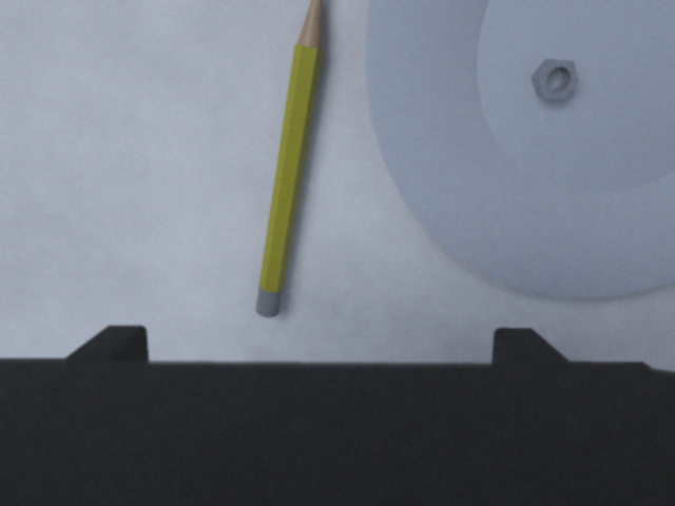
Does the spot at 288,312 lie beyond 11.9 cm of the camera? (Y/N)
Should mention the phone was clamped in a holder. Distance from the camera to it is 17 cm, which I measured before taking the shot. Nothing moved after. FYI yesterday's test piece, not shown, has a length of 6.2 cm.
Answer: Y
